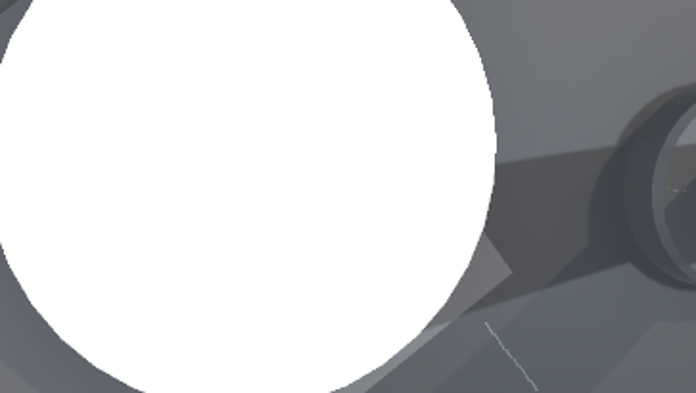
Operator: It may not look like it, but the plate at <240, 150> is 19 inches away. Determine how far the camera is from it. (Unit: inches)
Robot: 19 inches
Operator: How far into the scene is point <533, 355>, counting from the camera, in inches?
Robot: around 22 inches
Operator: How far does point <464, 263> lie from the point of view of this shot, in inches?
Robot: around 20 inches
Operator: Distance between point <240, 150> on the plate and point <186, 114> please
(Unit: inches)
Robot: around 1.4 inches
